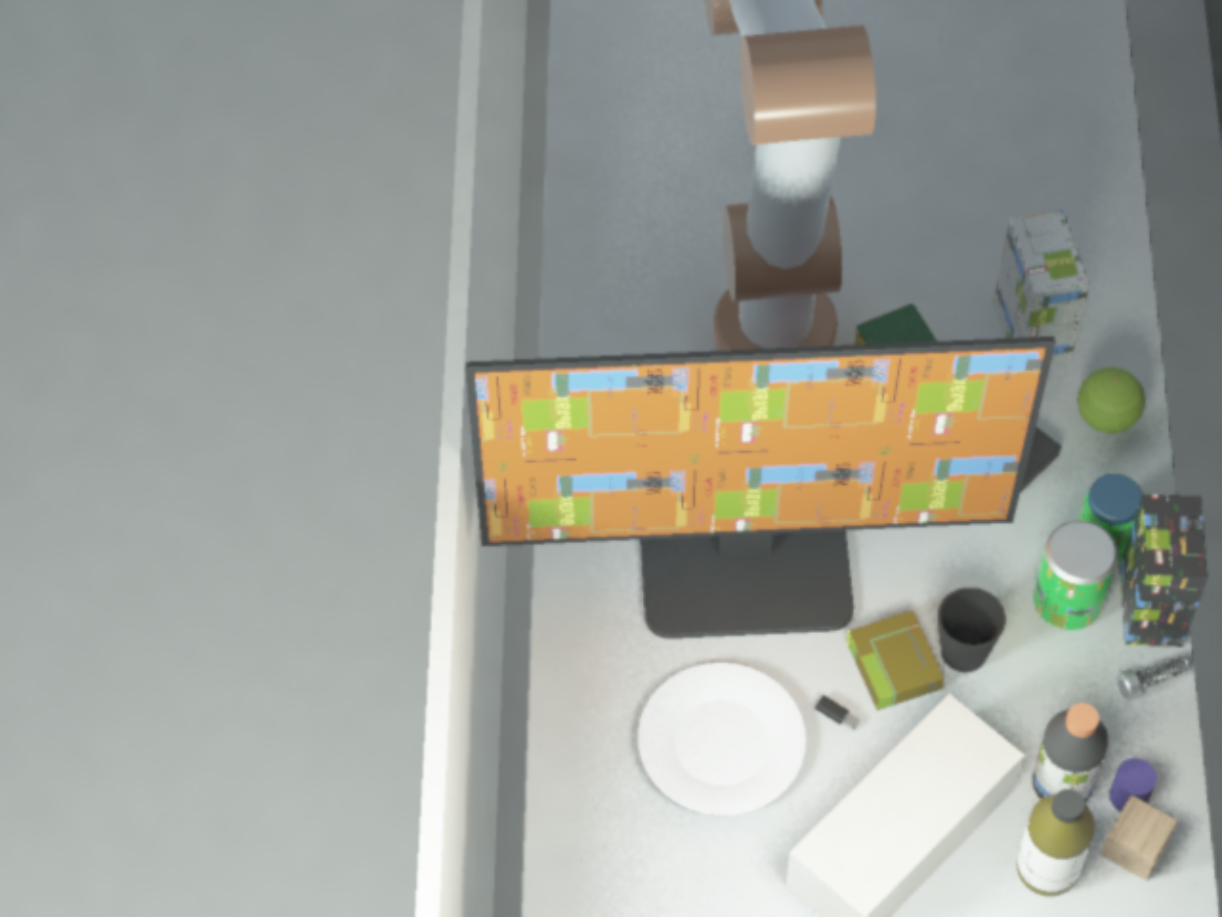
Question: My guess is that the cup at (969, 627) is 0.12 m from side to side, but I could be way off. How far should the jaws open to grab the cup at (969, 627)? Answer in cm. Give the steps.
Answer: Depth: about 293.1 cm
Opposite edges: (940, 629), (1003, 629)
Span in pixels = 1003 - 940 = 63 px
Focal length: about 2840 px
Real span = depth * span in pixels / focal length = 293.1 * 63 / 2840 = 6.5 cm
